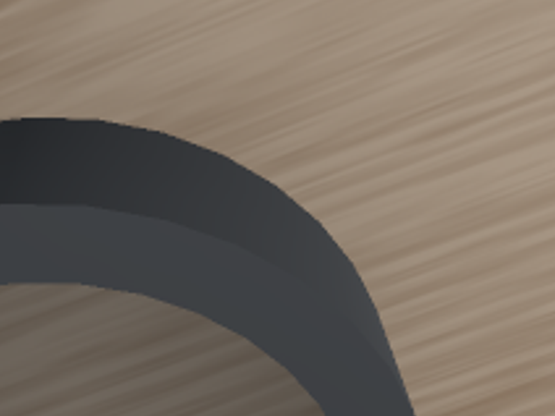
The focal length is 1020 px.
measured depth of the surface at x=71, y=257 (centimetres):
10.7
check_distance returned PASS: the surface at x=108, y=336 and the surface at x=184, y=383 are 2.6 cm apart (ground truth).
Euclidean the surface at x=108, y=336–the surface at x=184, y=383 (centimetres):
2.6
